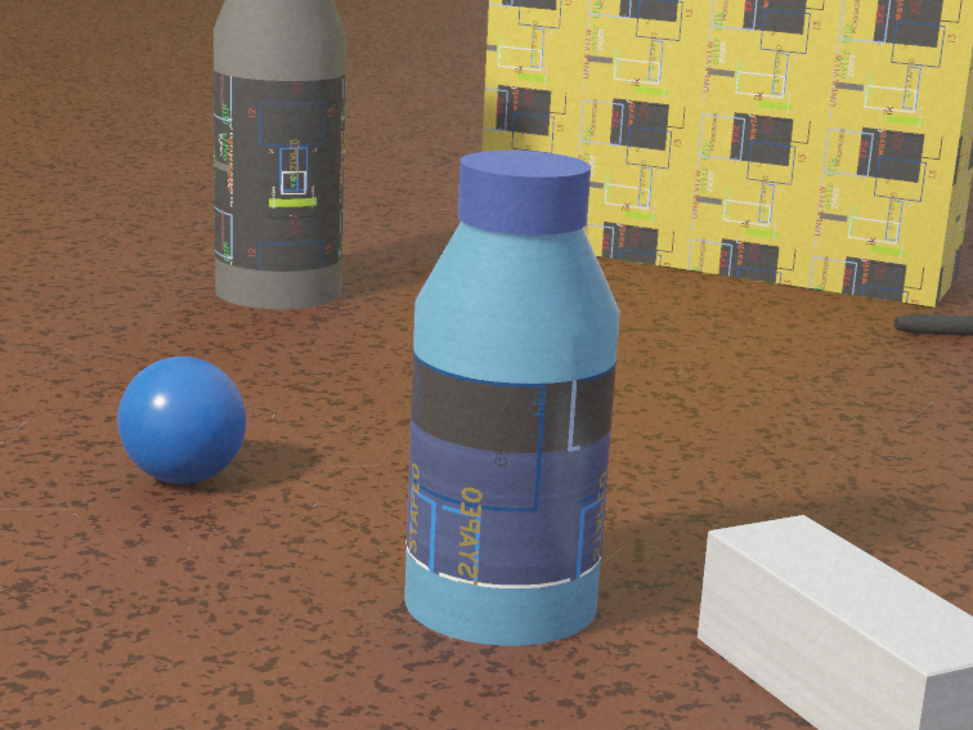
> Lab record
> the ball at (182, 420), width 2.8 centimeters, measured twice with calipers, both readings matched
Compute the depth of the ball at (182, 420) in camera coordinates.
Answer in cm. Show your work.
Actual span = 2.8 cm (given)
Opposite edges: (119, 420), (245, 420)
Apparent span = 245 - 119 = 126 px
Focal length: about 1750 px
Depth = focal length * actual span / apparent span = 1750 * 2.8 / 126 = 38.9 cm
